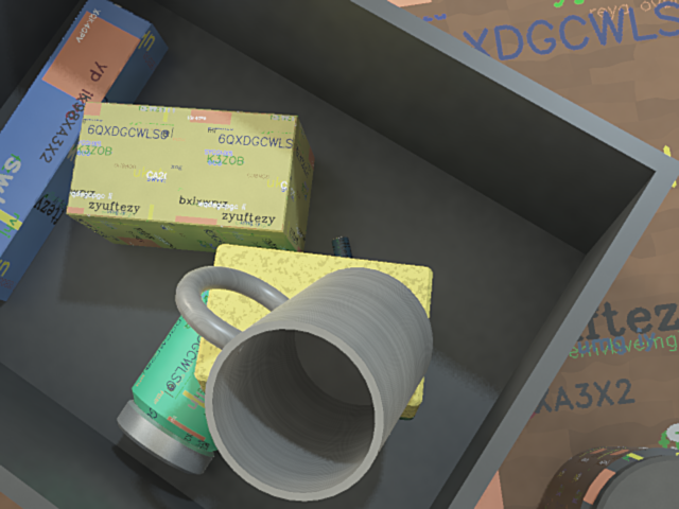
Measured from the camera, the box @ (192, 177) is 47.8 cm away.
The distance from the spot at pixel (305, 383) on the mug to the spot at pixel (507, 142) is 15.1 cm.
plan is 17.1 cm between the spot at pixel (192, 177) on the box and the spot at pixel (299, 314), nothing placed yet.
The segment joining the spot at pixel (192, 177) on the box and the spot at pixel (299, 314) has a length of 18.3 cm.
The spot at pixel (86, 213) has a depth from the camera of 47.9 cm.
